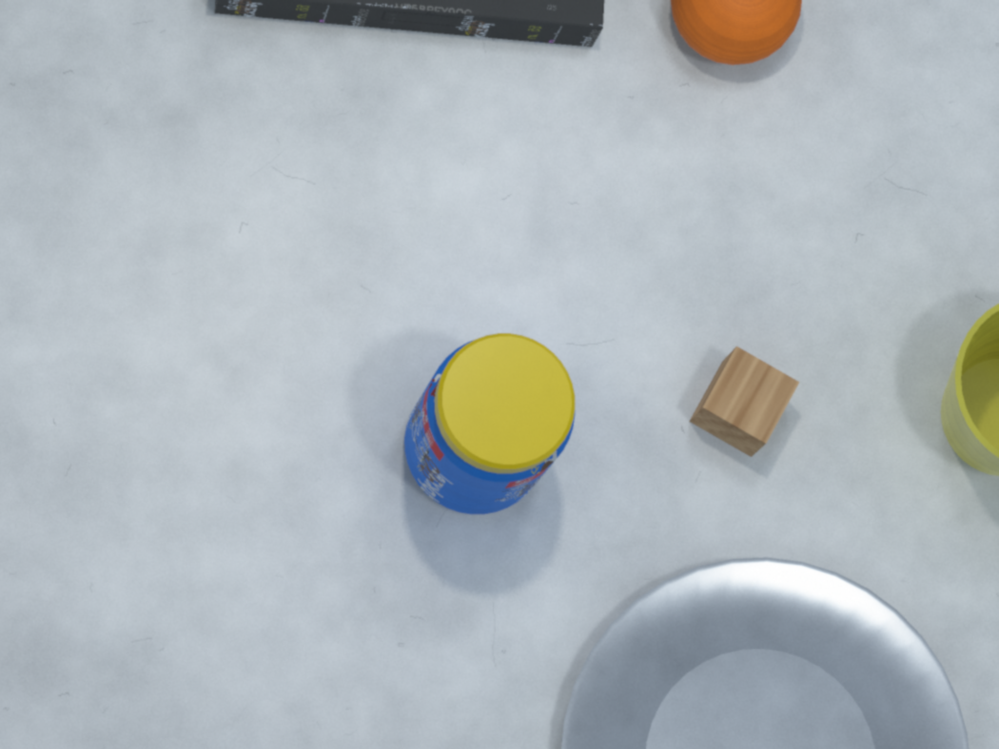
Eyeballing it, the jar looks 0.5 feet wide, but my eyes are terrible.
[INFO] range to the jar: 5.9 feet
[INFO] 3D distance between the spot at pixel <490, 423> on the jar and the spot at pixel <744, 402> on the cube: 0.5 feet
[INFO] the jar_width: 0.2 feet
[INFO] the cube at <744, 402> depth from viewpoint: 6.3 feet
